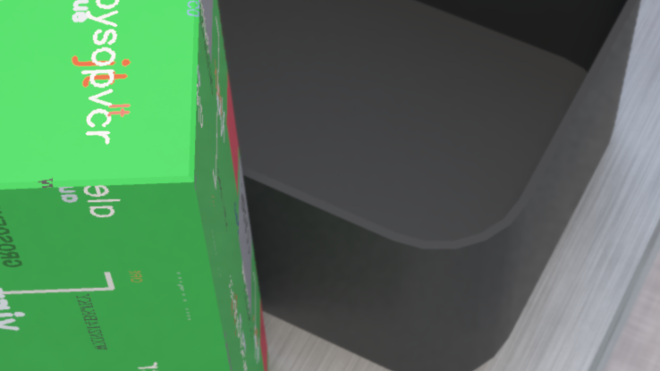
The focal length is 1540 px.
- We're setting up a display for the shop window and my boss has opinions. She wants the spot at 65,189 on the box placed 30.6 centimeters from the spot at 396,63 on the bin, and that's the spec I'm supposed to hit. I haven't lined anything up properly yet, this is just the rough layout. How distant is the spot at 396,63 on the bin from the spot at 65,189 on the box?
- 26.9 centimeters.
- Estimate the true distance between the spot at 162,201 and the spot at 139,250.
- 1.8 centimeters.
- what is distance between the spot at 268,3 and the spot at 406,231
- 10.4 centimeters.
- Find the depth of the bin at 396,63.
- 52 centimeters.
